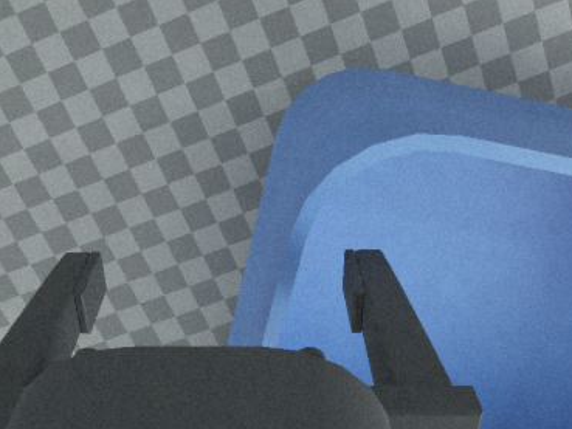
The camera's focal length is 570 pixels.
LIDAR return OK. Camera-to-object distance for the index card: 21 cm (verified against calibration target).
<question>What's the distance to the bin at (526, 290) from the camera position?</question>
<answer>Approximately 23.2 cm.</answer>
